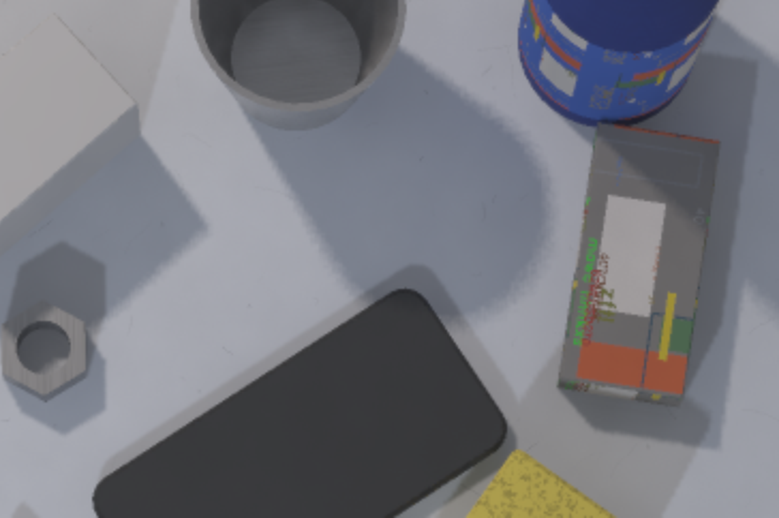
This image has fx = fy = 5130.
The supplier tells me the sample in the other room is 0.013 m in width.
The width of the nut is 0.03 m.
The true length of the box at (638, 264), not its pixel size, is 0.1 m.
